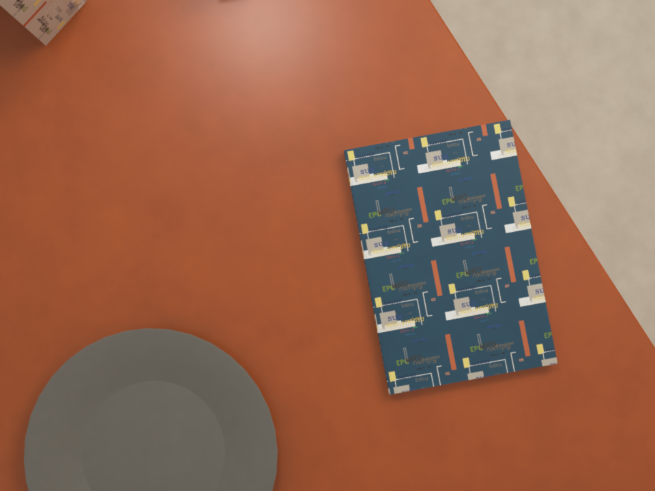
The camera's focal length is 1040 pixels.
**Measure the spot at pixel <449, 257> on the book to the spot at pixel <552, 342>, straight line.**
127 mm

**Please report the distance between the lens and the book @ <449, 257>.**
1002 mm

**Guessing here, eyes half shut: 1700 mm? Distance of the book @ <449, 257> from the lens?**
1002 mm

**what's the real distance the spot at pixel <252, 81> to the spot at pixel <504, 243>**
292 mm

